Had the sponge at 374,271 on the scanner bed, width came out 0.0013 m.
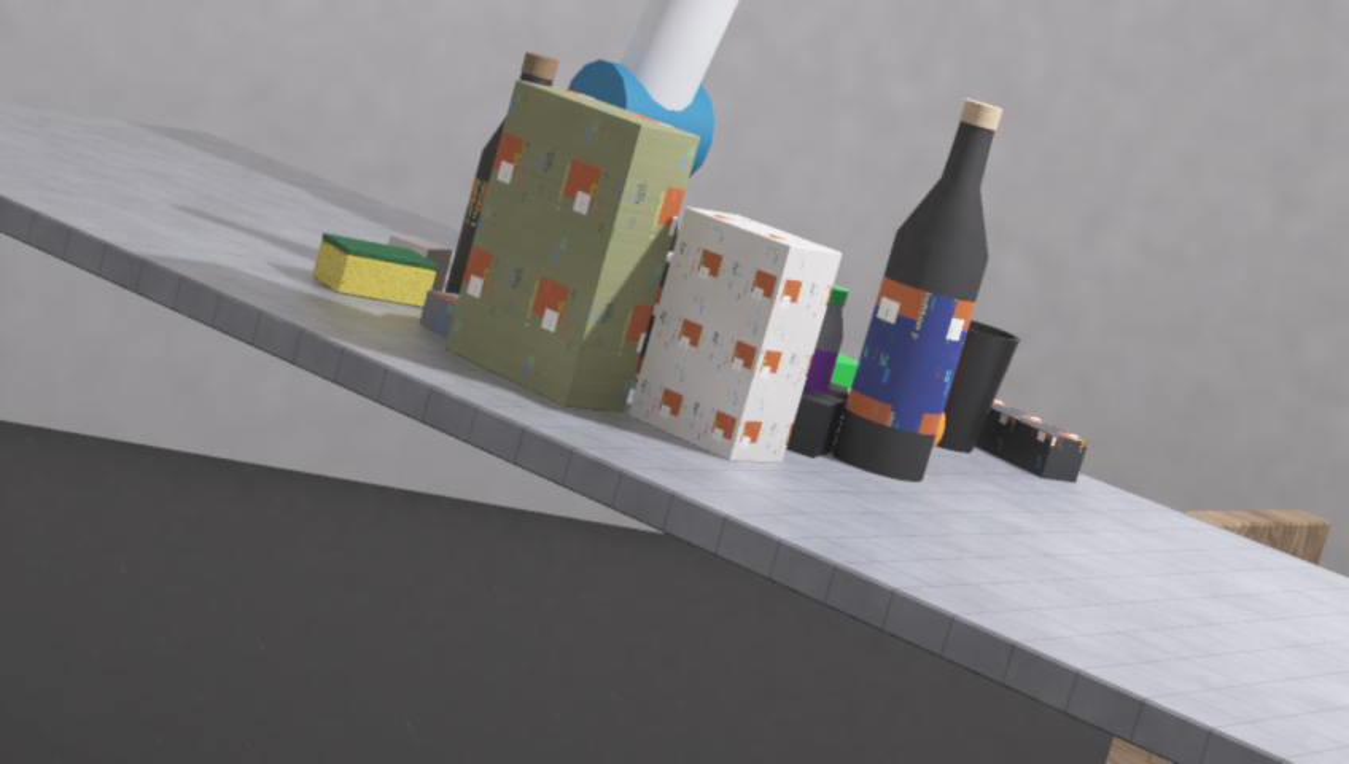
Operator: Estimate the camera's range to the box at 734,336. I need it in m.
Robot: About 2.03 m from the camera.
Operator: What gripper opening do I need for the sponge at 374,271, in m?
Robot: That 0.0013 m doesn't fit this picture. I'd estimate 0.05 m.
